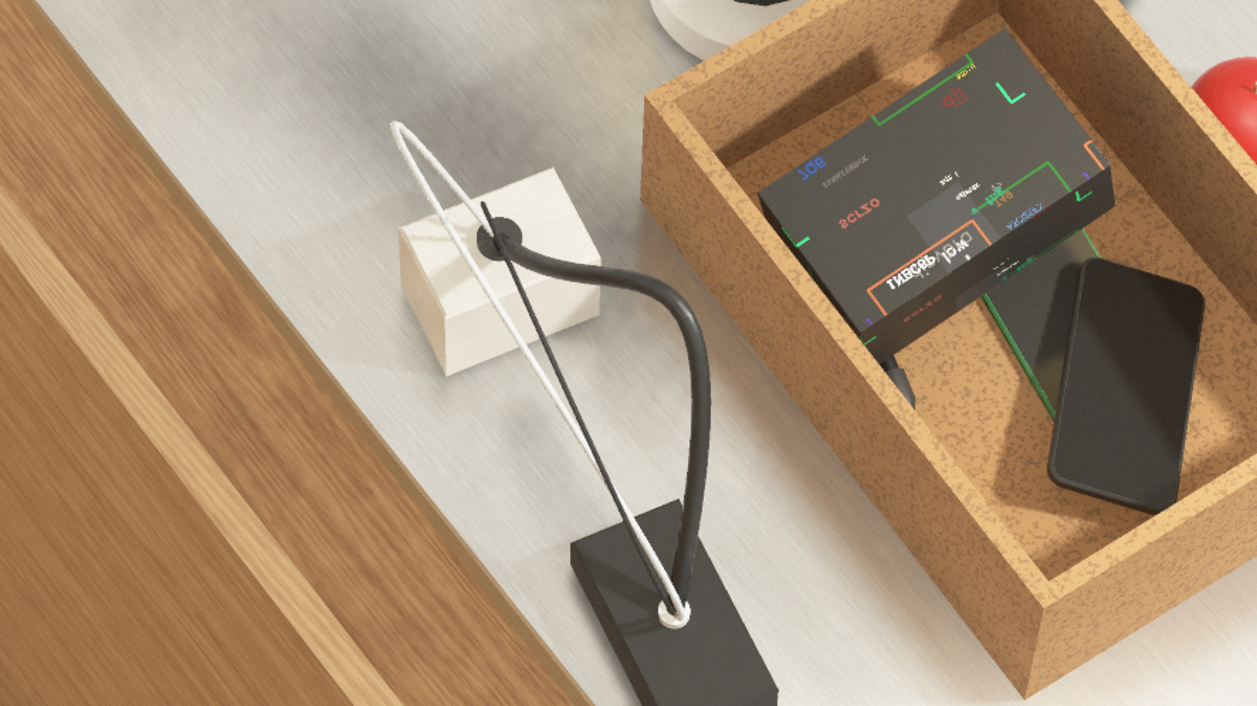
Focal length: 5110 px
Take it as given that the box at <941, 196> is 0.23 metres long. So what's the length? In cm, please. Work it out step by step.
True size: about 23.0 cm (given)
No estimate is needed, so the answer is 23.0 cm.
